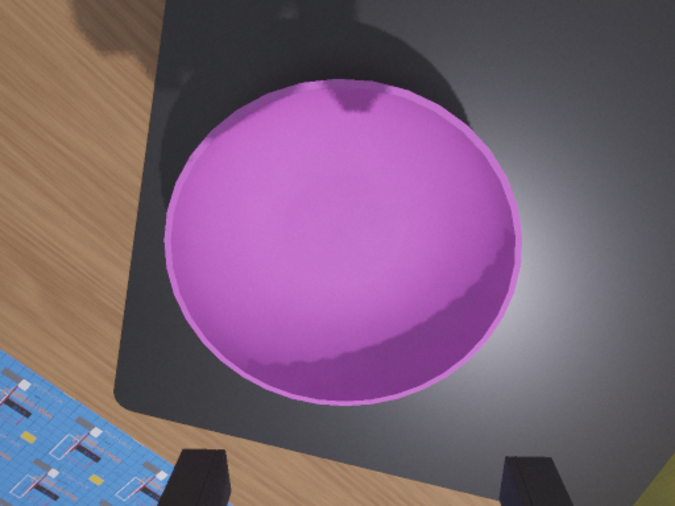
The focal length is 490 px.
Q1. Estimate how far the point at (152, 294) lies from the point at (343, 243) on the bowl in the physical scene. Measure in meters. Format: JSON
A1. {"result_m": 0.12}

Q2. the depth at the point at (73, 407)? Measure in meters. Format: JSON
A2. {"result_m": 1.185}

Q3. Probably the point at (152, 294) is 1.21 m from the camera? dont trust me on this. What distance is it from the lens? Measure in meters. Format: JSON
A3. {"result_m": 0.291}

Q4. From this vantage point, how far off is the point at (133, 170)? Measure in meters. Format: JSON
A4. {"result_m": 0.262}

